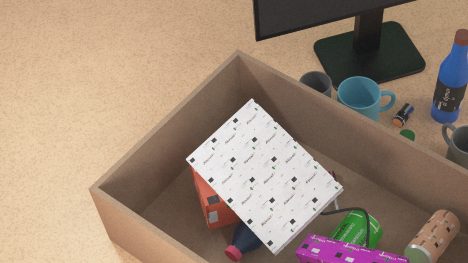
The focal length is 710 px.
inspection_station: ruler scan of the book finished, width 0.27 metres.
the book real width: 0.27 metres
